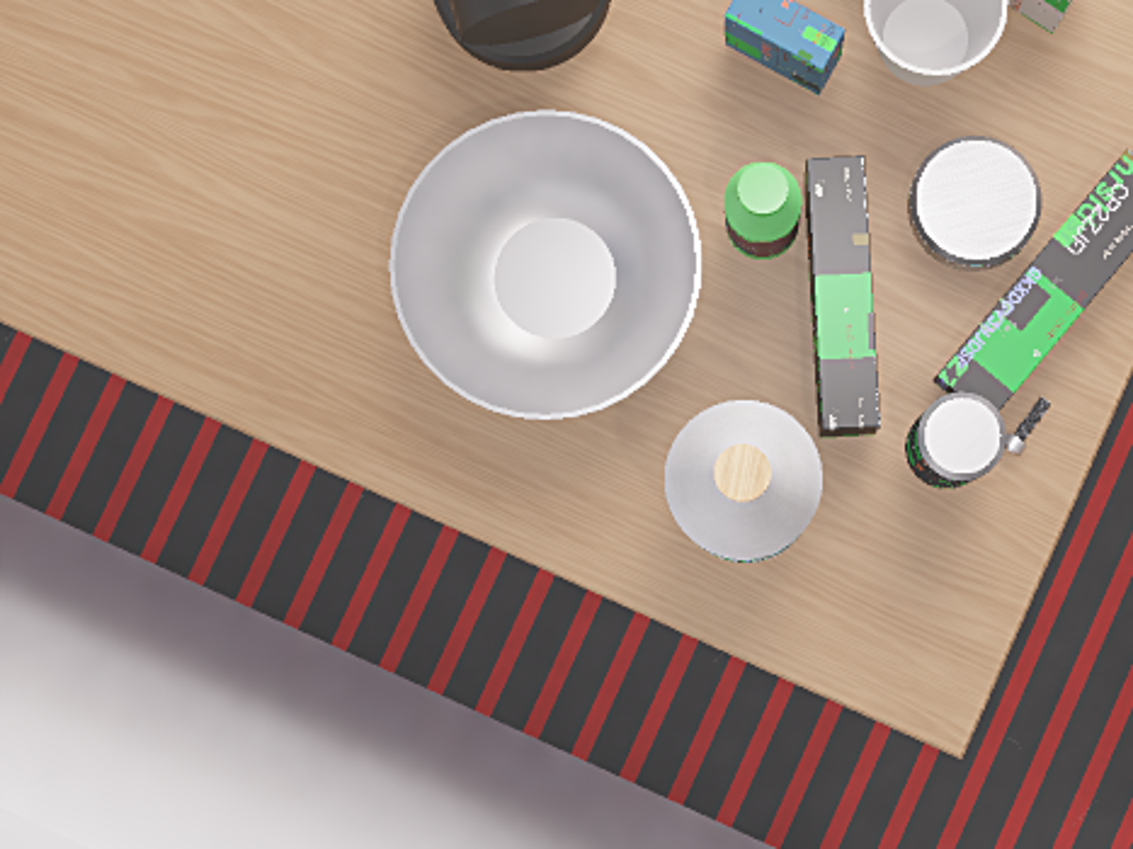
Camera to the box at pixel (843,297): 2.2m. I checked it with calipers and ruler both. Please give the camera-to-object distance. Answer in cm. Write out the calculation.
Distance = 220.0 cm (as stated)
No estimate is needed, so the answer is 220.0 cm.
